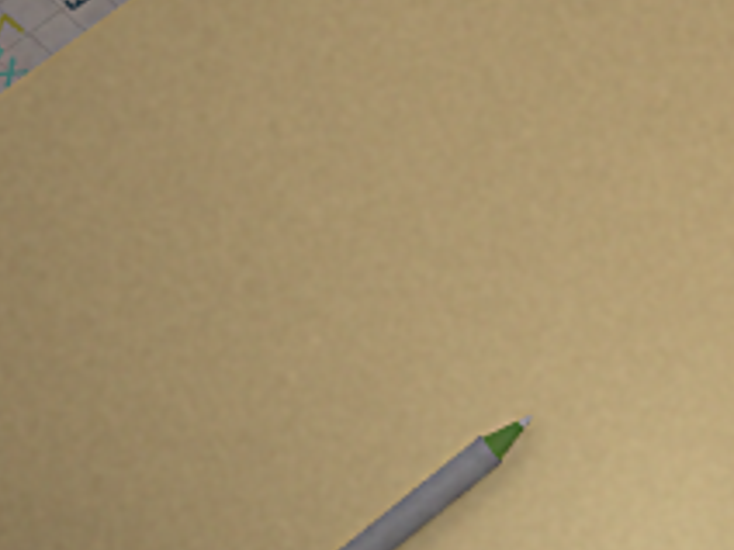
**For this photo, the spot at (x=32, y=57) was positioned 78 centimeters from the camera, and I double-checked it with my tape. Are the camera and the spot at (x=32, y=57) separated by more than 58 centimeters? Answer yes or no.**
yes

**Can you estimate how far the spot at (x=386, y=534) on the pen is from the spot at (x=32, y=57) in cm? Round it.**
64

